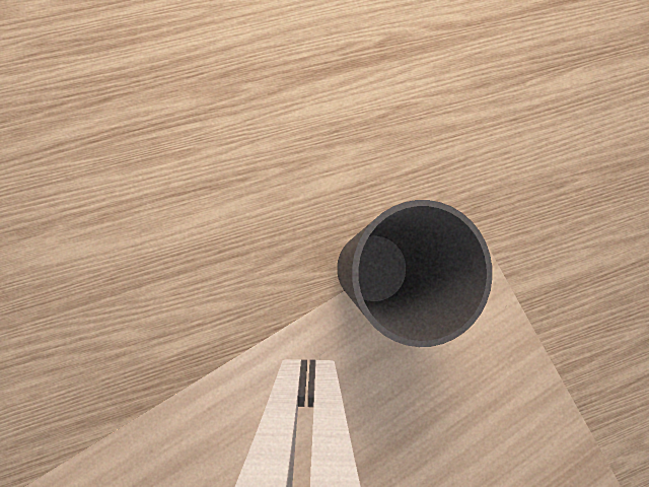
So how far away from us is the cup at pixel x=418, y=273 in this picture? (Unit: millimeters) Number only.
298

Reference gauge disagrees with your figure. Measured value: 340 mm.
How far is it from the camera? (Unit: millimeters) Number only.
340

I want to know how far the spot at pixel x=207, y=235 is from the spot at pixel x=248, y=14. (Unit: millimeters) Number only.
166

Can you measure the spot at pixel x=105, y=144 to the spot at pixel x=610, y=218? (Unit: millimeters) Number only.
400

